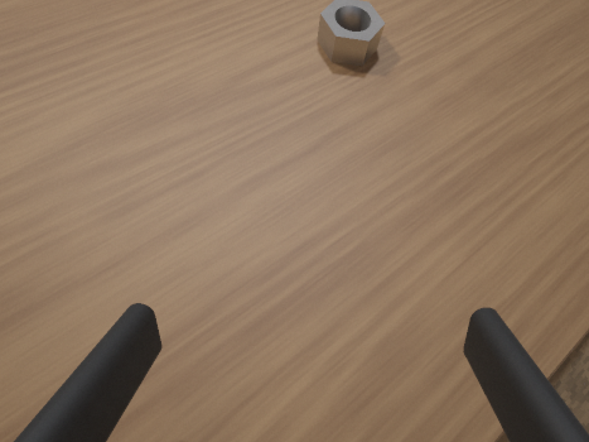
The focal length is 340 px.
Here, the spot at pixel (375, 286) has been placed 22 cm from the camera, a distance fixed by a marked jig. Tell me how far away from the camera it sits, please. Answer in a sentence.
The camera depth at the spot at pixel (375, 286) is 22 cm.
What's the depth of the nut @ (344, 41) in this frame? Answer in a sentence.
The distance between the lens and the nut @ (344, 41) is 27.8 cm.
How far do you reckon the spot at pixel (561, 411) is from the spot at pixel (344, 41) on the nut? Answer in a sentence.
A straight line from the spot at pixel (344, 41) on the nut to the spot at pixel (561, 411) would be 27.8 cm long.
